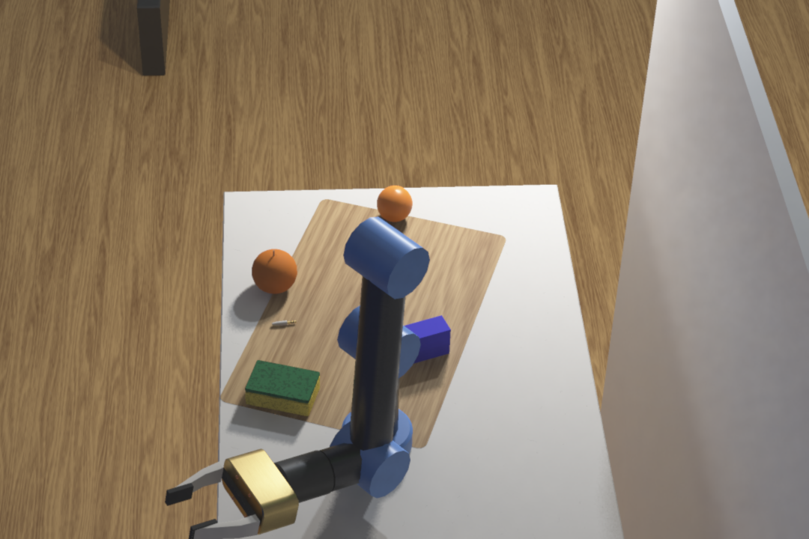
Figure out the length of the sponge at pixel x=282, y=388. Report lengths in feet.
0.3 feet

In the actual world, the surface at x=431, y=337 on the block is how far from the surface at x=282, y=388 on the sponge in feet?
0.8 feet

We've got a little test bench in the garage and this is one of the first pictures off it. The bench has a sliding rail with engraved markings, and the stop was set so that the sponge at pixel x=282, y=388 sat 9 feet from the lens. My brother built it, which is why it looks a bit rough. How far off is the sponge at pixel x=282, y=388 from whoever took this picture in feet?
9 feet

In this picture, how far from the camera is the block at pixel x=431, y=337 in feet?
9.2 feet

